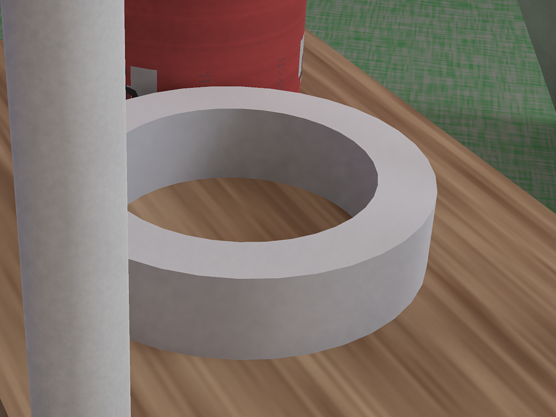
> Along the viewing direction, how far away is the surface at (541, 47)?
0.758 metres
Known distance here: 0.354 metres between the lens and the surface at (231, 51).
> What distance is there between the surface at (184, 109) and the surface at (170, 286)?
0.088 metres
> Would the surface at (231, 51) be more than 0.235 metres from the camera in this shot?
yes
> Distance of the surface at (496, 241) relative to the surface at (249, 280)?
0.097 metres
